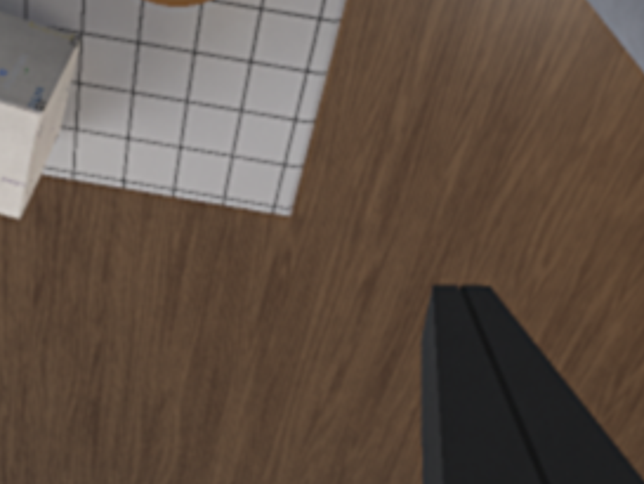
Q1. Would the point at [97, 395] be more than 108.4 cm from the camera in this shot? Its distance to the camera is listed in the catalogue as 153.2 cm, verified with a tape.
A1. yes

